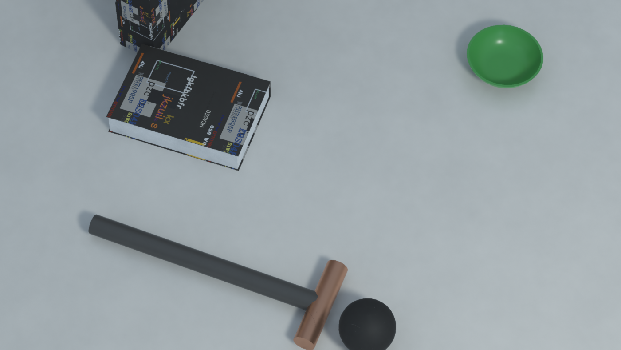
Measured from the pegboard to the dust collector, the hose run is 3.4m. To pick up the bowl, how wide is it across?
0.1m.
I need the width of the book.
0.12m.
